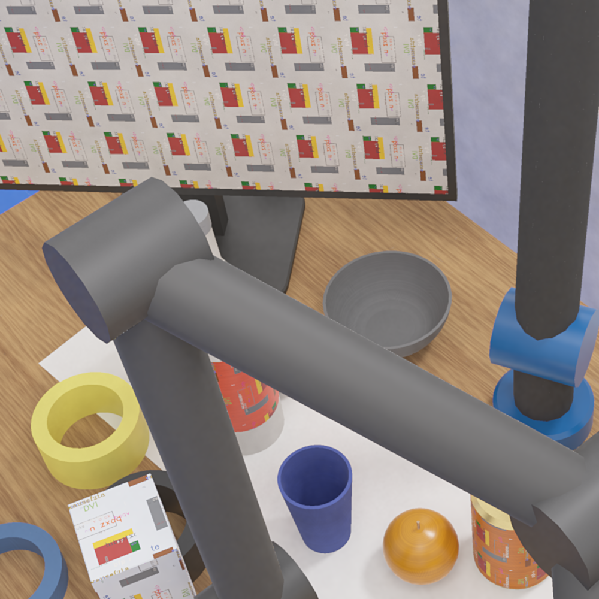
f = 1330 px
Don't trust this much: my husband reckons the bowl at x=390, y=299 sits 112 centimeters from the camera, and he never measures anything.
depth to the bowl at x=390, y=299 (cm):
139
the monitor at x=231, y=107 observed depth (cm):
131
